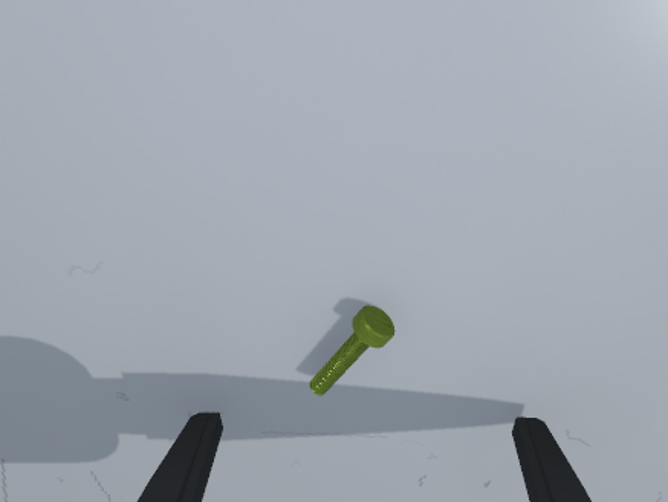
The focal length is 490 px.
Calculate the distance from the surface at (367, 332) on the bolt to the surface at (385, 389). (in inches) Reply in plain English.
Straight-line distance, the surface at (367, 332) on the bolt to the surface at (385, 389): 1 inch.

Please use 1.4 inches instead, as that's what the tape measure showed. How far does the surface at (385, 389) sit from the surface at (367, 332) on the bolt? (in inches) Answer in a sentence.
In the real scene, the surface at (367, 332) on the bolt and the surface at (385, 389) are separated by 1.4 inches, point to point.

